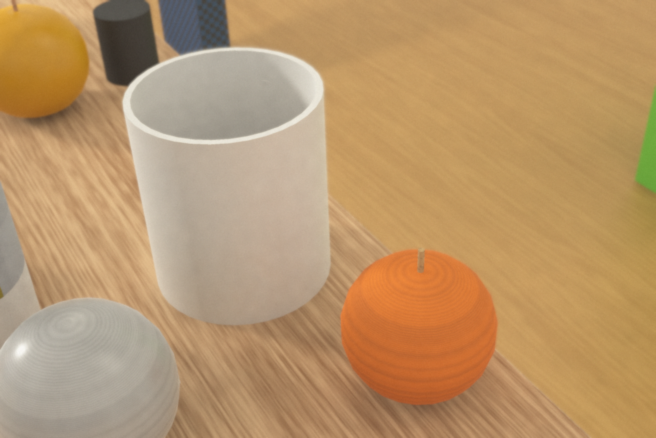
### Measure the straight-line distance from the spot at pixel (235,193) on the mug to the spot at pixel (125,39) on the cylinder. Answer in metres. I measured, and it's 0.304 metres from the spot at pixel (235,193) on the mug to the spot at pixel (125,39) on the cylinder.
0.304 metres

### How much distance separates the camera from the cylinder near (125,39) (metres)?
0.666 metres

